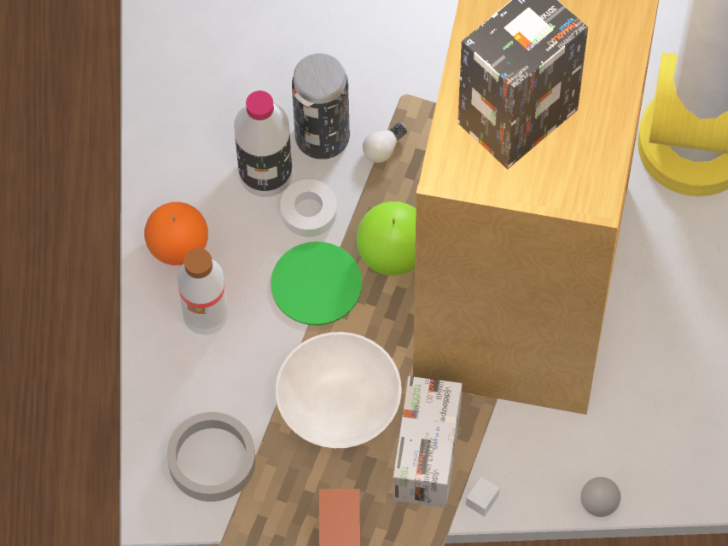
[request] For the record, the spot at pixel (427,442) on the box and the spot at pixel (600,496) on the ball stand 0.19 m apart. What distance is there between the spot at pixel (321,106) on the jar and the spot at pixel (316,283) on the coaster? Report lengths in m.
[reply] 0.2 m
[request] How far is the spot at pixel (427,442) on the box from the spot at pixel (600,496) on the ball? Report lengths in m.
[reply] 0.19 m
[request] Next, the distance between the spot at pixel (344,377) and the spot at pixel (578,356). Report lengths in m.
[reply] 0.29 m
